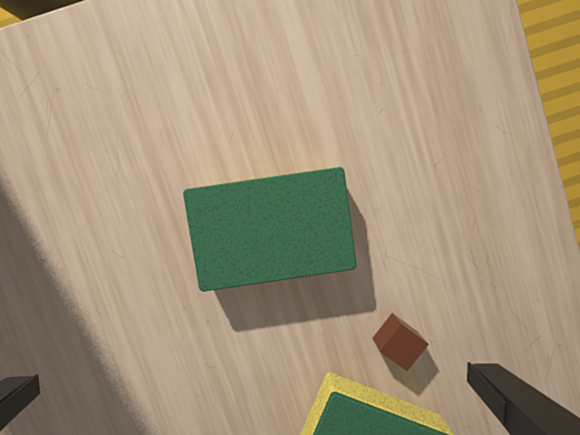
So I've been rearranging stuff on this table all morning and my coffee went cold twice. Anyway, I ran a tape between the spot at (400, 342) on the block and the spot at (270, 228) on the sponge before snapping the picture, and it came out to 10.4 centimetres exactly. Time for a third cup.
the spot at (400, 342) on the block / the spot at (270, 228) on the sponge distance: 10.4 centimetres
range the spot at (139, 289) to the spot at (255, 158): 11.1 centimetres
